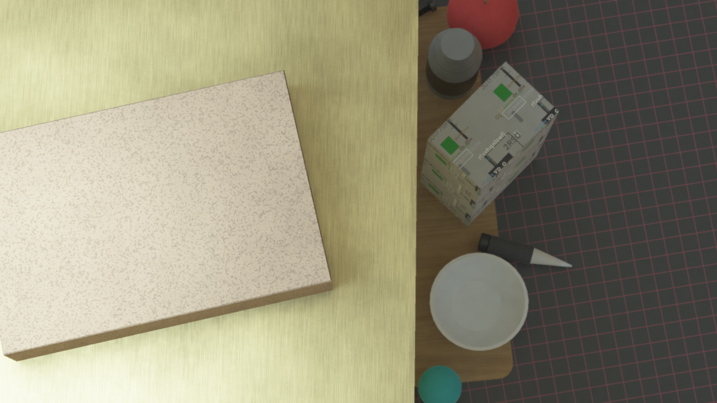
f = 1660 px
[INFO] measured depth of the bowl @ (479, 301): 61 inches
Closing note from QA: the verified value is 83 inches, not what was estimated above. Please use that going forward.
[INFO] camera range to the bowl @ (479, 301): 83 inches
